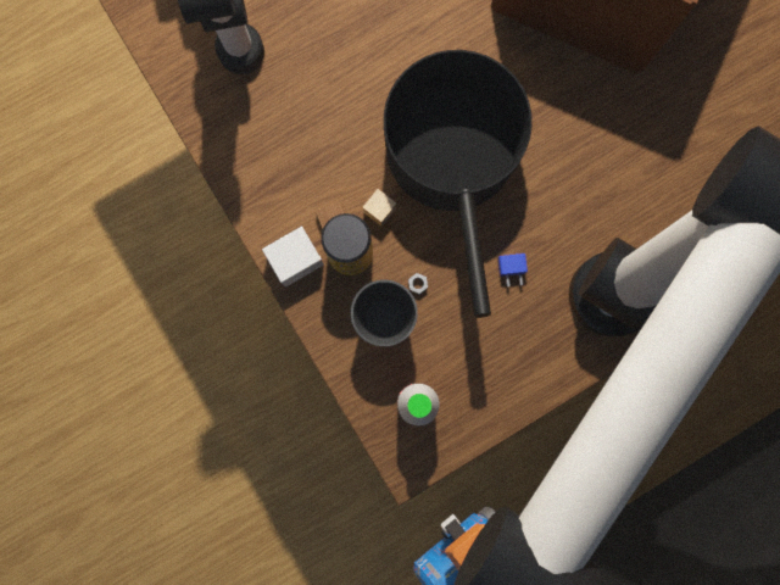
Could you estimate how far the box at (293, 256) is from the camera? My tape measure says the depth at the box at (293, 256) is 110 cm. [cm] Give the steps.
Distance ≈ 110.0 cm, as given
Answer: 110.0 cm
